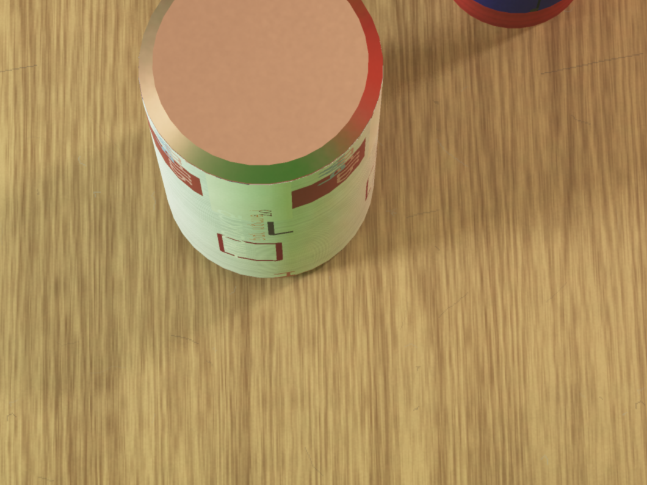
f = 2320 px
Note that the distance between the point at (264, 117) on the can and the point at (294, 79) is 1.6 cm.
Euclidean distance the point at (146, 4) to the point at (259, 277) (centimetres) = 12.1
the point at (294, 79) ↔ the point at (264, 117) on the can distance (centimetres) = 1.6
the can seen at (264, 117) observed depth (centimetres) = 74.7
